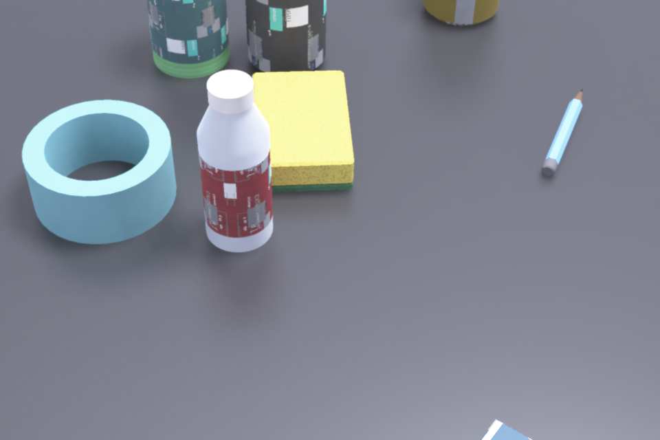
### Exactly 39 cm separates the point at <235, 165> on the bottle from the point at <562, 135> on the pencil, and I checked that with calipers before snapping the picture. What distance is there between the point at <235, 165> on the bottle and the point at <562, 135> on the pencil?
39 cm.

